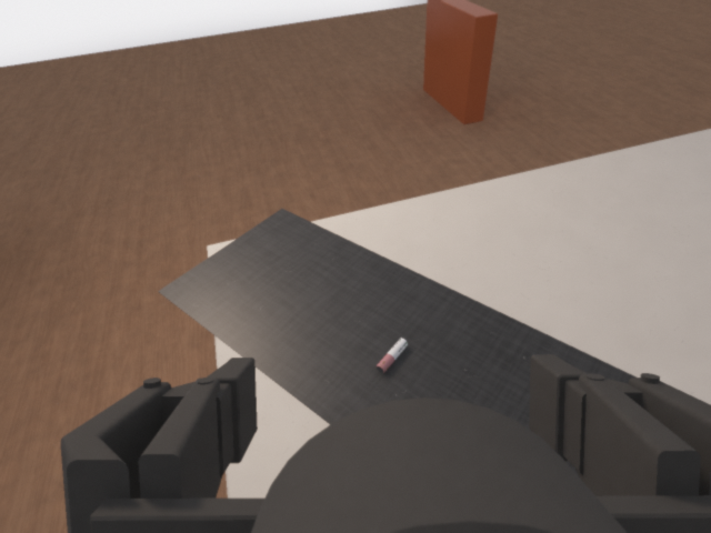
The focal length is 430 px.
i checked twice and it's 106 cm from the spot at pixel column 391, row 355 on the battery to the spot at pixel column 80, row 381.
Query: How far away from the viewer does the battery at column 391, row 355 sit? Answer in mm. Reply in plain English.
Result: It's 378 millimetres away.
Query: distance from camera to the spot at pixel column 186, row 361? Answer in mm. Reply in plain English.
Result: The camera is 1135 millimetres from the spot at pixel column 186, row 361.
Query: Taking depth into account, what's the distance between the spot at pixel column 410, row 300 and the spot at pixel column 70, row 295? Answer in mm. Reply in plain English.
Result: I get 1308 millimetres.
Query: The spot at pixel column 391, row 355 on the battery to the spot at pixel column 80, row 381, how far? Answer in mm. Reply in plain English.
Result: The answer is 1060 millimetres.
